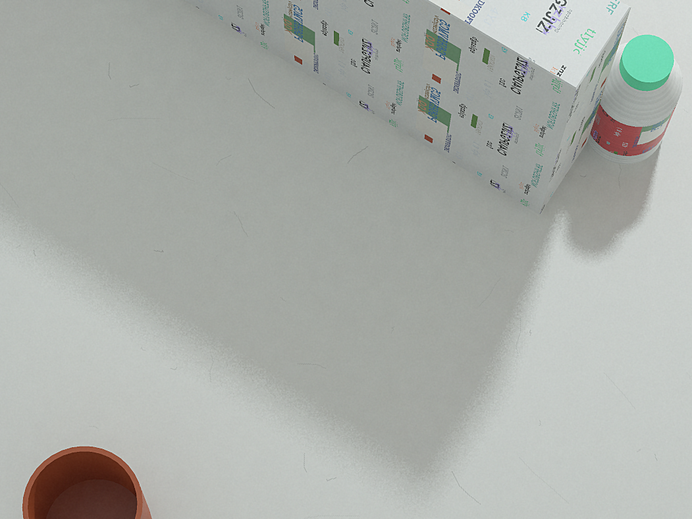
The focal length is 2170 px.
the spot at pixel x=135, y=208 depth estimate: 1.3m
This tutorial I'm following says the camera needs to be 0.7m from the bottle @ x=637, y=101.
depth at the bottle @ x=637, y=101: 1.3m
